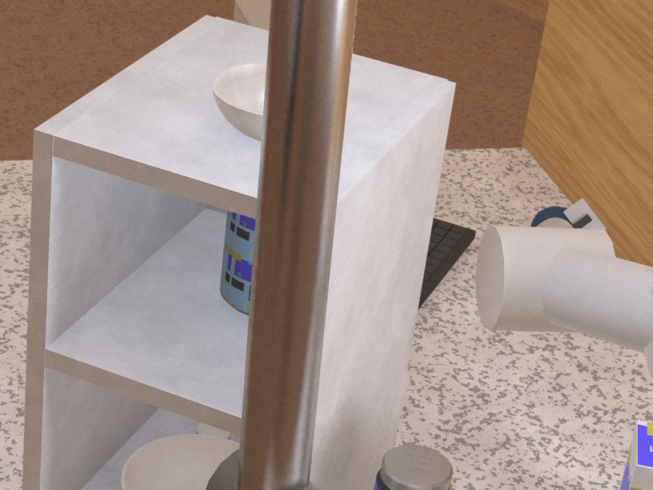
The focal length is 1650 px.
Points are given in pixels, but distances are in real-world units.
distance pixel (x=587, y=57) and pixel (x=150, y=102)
roughly 0.93m

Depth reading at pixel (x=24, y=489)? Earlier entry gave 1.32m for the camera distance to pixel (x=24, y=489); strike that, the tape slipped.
The camera is 1.45m from pixel (x=24, y=489).

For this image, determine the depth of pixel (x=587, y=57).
It's roughly 2.13m from the lens.

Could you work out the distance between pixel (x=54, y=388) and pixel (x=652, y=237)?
It's about 0.86m.

